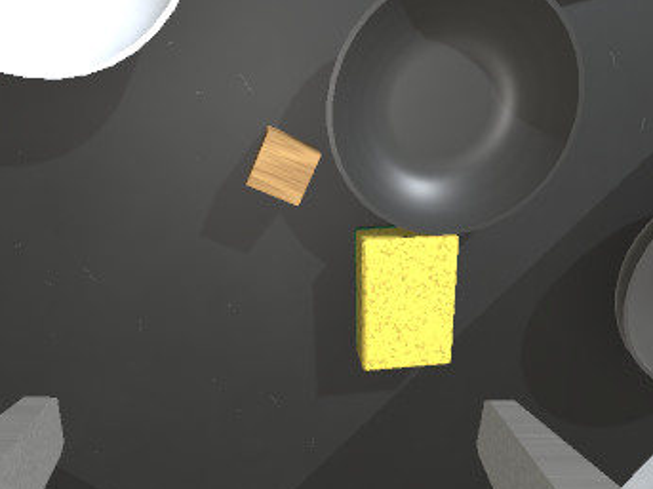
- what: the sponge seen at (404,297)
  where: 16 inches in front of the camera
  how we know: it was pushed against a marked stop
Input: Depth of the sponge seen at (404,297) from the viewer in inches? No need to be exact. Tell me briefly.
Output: According to the information above, 16 inches.
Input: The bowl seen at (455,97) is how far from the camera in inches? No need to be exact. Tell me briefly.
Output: The depth is 15 inches.
